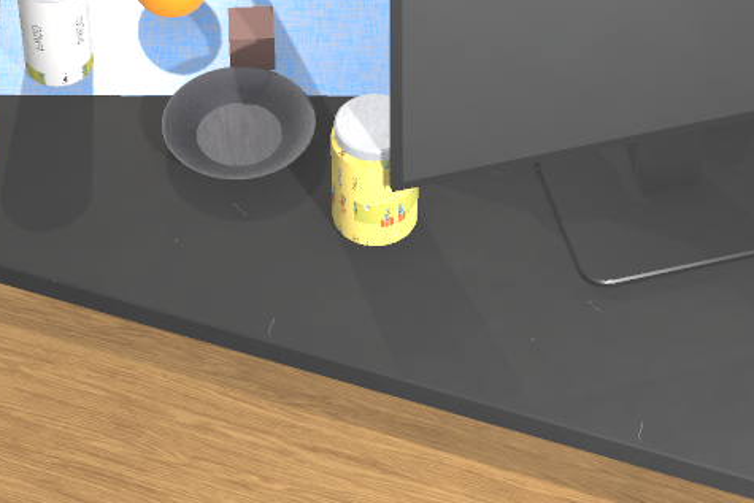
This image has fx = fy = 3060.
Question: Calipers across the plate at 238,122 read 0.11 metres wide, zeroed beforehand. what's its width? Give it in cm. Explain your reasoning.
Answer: Physical size = 11.0 cm (from the question)
So the width is 11.0 cm.
